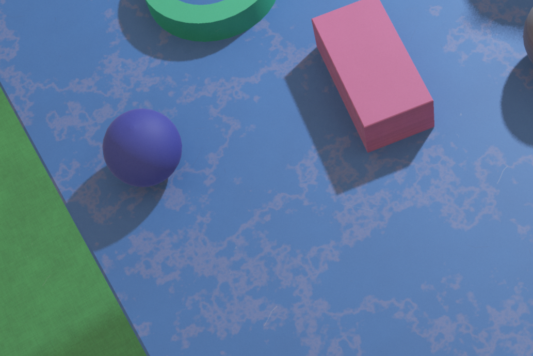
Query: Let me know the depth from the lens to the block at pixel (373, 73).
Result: 757 mm.
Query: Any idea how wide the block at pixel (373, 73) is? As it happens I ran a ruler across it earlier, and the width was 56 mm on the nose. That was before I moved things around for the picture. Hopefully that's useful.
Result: 56 mm.
